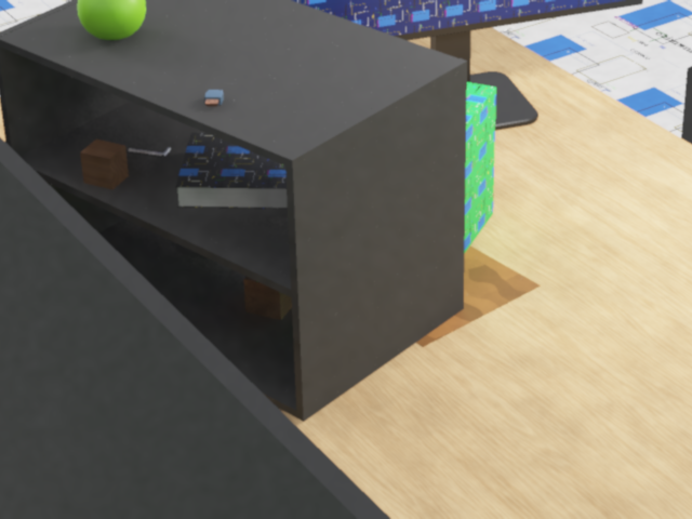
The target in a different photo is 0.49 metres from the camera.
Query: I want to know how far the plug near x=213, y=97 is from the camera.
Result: 2.05 metres.
